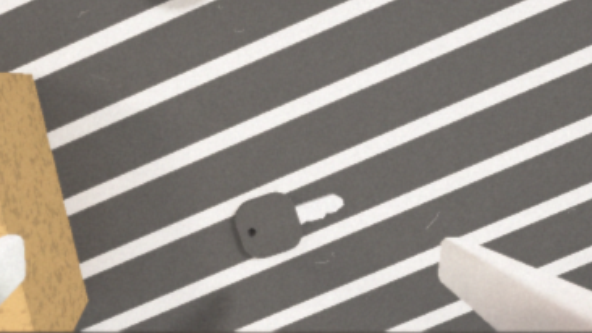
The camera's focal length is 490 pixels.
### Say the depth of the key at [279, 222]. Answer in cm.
about 22.1 cm

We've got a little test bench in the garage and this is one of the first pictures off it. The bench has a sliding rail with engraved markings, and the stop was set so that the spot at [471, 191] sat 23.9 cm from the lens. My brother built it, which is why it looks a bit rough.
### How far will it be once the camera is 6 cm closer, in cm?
17.9 cm

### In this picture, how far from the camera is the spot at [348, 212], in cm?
about 23 cm

